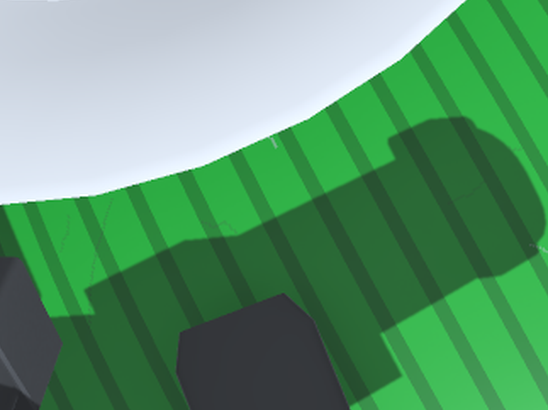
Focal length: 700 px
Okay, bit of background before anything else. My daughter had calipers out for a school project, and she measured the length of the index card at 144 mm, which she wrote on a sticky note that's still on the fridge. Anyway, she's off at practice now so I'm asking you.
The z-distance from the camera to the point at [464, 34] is 127 mm.
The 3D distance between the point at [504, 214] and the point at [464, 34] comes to 36 mm.
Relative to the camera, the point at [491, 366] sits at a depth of 116 mm.
